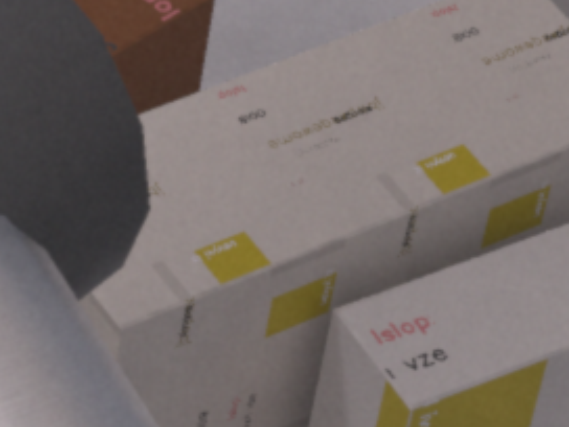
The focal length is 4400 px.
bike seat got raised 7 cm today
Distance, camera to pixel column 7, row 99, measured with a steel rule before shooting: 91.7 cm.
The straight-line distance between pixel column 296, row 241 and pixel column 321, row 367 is 5.7 cm.
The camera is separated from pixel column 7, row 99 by 91.7 cm.
